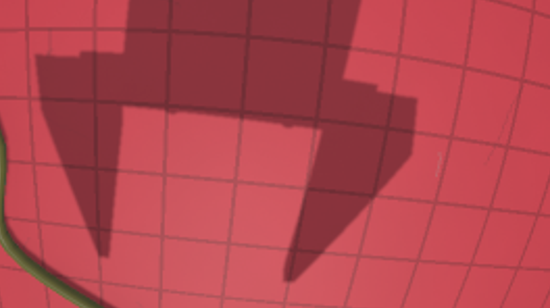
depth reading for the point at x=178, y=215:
15.3 cm.
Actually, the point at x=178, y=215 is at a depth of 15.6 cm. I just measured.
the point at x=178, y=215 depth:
15.6 cm.
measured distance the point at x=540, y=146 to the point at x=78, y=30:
16.3 cm.
